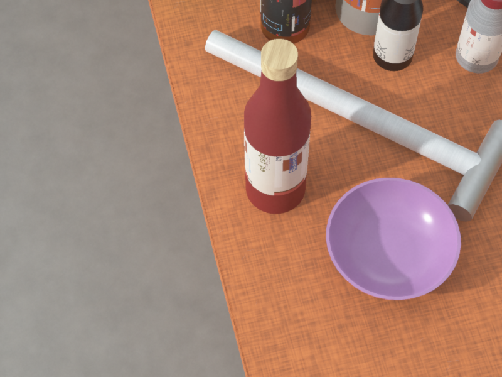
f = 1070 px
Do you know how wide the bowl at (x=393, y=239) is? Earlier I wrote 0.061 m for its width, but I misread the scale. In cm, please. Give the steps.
Distance from the camera ≈ 100.5 cm
Opposite edges: (326, 239), (460, 239)
Apparent size = 460 − 326 = 134 px
Real size = distance from the camera × apparent size / focal length = 100.5 × 134 / 1070 = 12.6 cm
